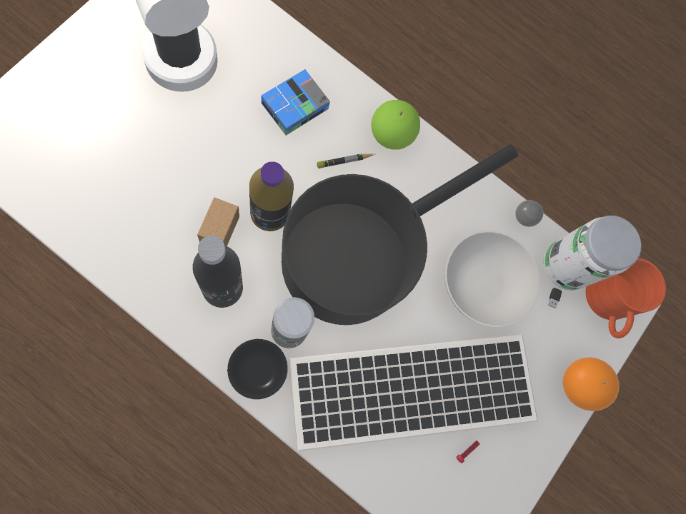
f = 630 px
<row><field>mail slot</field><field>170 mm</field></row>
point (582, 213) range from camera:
2049 mm
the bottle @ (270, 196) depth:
836 mm
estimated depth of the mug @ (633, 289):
1008 mm
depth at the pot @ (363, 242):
974 mm
